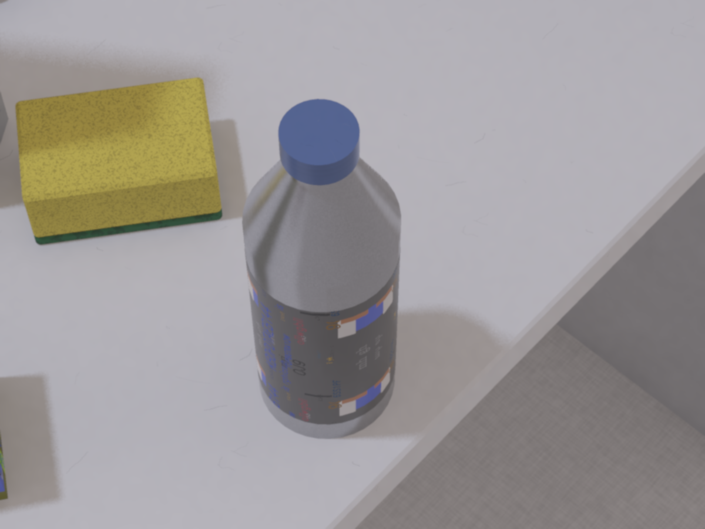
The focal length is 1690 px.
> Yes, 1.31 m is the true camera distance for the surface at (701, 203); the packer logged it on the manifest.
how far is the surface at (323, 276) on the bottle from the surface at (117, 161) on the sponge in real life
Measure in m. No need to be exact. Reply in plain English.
I get 0.18 m.
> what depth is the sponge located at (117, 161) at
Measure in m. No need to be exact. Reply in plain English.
0.78 m from the camera.
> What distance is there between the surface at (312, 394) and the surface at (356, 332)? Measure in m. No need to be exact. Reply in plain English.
I get 0.05 m.
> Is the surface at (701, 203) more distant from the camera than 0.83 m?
yes
